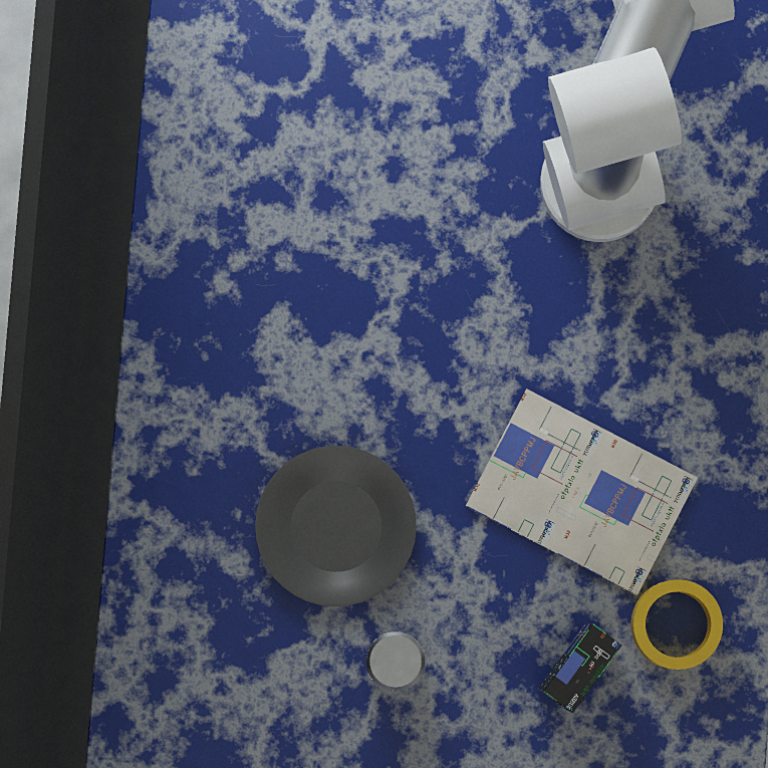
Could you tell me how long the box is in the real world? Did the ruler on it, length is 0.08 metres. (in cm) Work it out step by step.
True size = 8.0 cm (given)
So the length is 8.0 cm.
